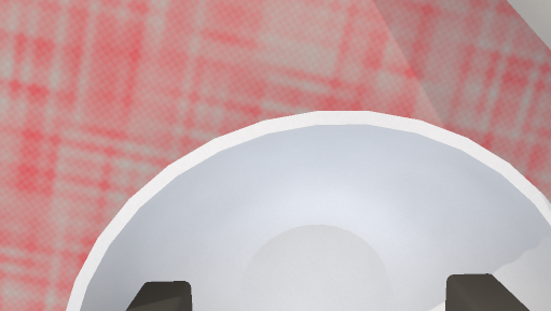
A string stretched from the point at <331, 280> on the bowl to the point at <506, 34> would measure 100mm.
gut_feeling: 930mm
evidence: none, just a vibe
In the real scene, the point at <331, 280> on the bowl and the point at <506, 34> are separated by 100mm, point to point.
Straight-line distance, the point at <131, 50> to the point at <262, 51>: 42mm.
